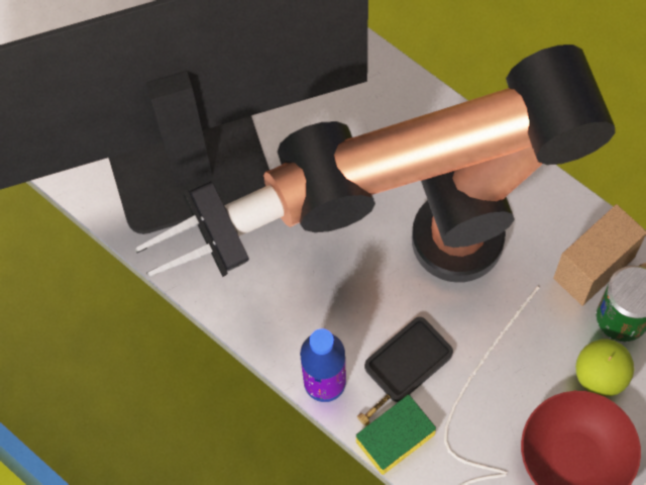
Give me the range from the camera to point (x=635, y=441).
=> about 6.2 feet
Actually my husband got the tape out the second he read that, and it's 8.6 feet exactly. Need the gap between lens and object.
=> 8.6 feet
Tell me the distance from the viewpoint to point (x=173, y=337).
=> about 12.6 feet
